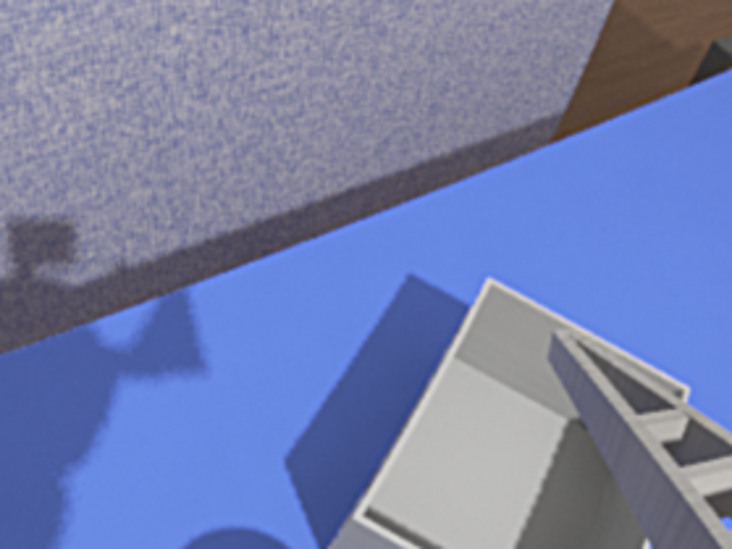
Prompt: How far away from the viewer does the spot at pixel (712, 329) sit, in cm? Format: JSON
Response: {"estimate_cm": 48.9}

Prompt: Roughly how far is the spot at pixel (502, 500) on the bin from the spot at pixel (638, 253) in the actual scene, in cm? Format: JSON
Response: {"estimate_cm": 25.4}

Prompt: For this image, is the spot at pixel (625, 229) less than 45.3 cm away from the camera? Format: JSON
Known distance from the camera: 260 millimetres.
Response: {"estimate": true}

